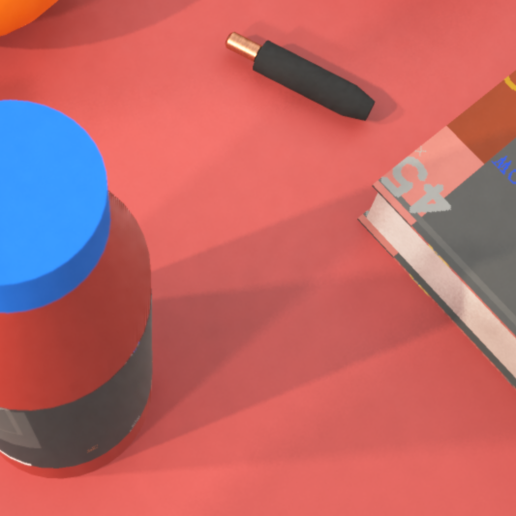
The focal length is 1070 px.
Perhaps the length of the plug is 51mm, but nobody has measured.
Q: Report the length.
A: about 48mm
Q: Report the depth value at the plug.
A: about 312mm
